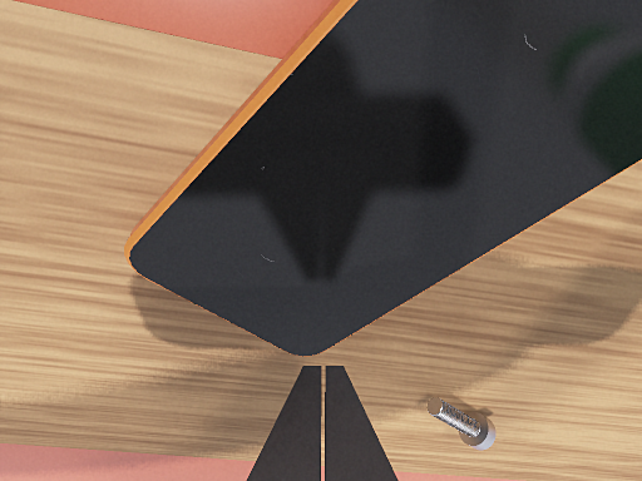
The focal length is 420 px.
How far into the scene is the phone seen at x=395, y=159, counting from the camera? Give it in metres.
0.1
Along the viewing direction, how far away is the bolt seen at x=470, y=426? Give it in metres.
0.189
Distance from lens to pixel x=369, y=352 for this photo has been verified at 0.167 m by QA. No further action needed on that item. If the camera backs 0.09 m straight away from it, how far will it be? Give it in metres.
0.257
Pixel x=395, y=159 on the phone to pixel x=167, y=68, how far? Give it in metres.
0.055
